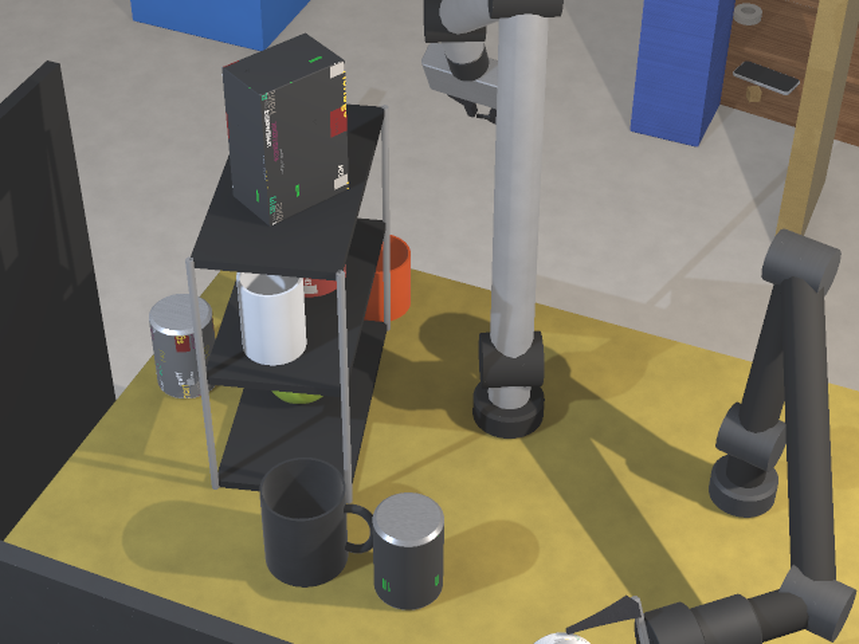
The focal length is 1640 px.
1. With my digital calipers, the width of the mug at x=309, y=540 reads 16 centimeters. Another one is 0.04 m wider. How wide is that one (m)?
That comes to 0.2 m.
